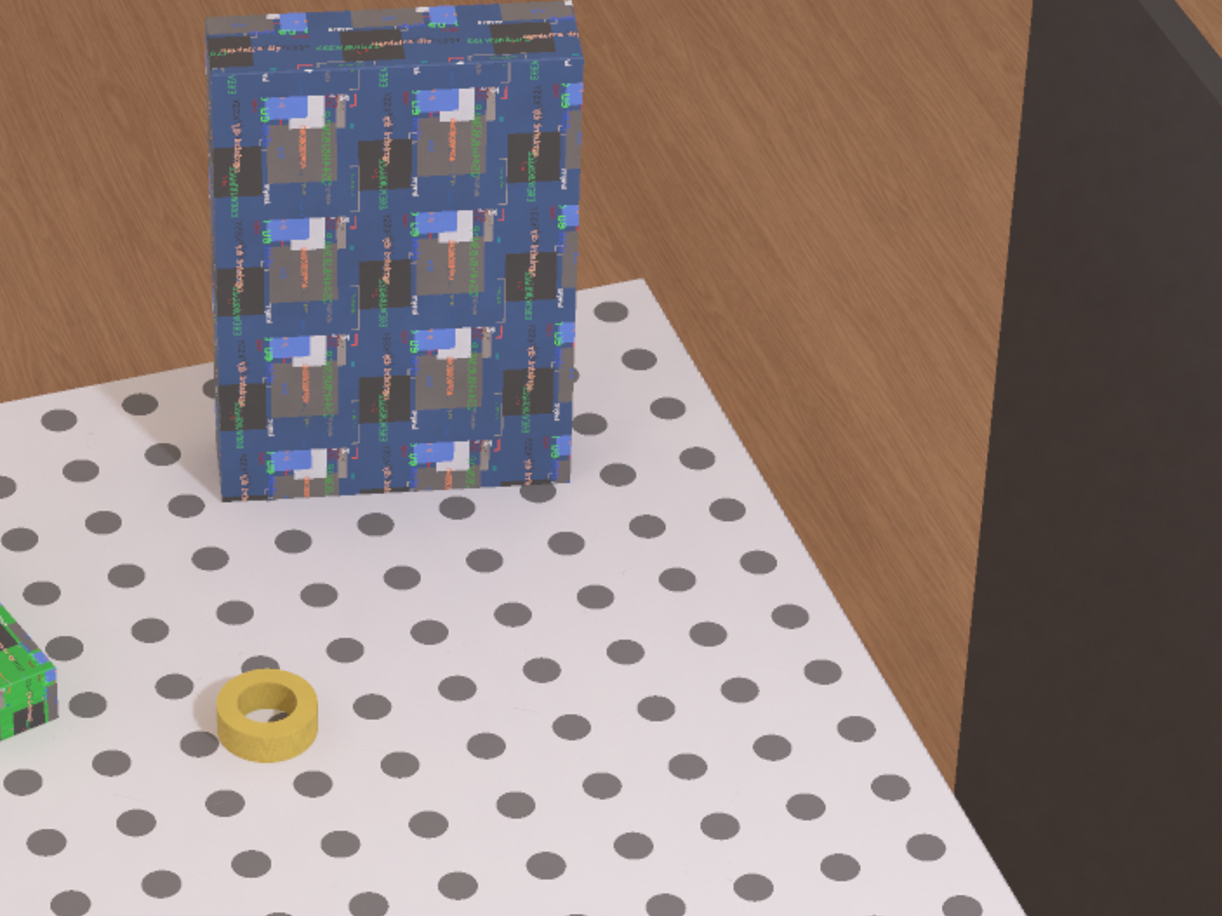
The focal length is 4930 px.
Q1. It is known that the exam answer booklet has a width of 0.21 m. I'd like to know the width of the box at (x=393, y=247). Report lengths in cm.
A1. roughly 20 cm

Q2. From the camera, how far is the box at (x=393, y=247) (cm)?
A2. roughly 267 cm

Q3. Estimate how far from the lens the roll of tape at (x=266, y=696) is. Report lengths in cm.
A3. roughly 263 cm

